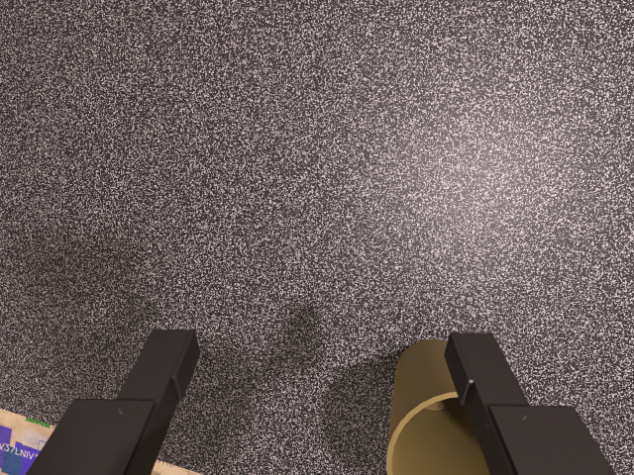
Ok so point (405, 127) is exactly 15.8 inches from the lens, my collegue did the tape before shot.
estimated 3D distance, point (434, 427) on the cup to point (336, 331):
5.6 inches
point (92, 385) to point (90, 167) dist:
11 inches
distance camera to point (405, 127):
15.8 inches
